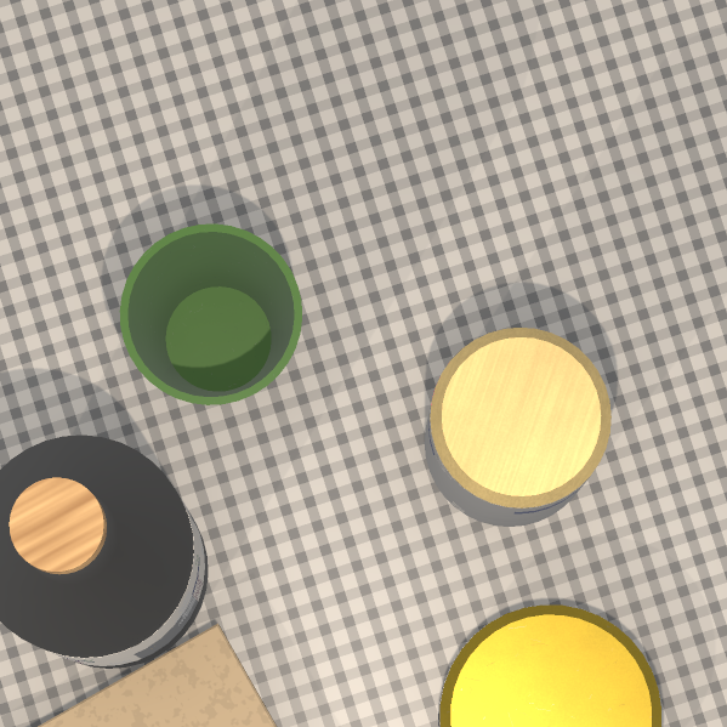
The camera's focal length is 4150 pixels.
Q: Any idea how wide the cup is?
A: About 0.07 meters
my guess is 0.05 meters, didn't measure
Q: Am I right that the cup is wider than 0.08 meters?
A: No
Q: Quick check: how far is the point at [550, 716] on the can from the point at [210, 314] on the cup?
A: About 0.21 meters
